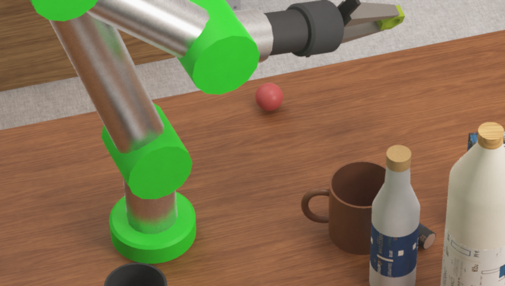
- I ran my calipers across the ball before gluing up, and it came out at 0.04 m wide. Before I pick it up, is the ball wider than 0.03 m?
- yep
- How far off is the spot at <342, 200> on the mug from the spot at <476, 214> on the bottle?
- Straight line: 0.33 m.
